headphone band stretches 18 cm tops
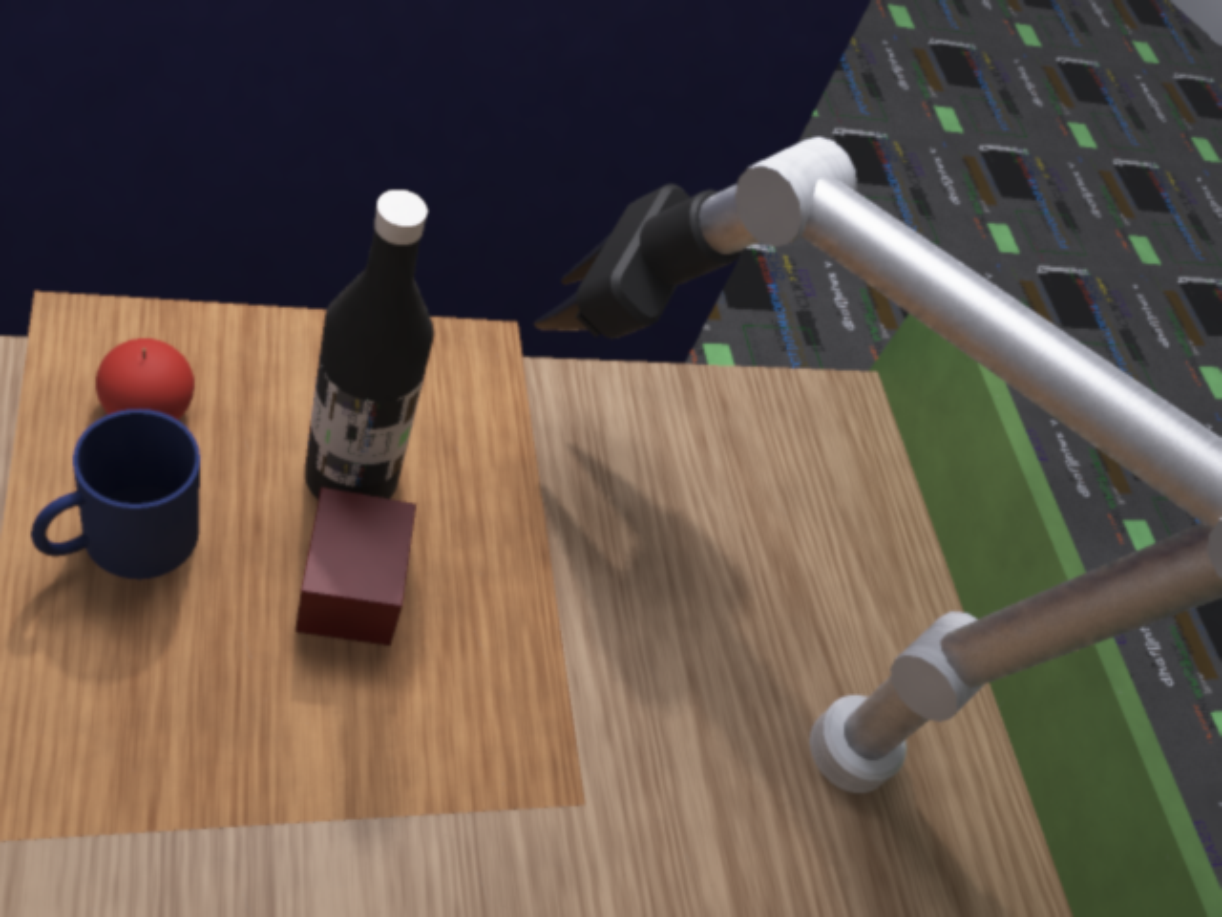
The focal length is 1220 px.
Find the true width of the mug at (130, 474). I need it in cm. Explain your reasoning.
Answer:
Depth ~ 86.5 cm
Edge pixels: (75, 475), (200, 512)
Size in pixels = sqrt((200 - 75)**2 + (512 - 475)**2) = 130 px
True size = depth * size in pixels / focal length = 86.5 * 130 / 1220 = 9.2 cm
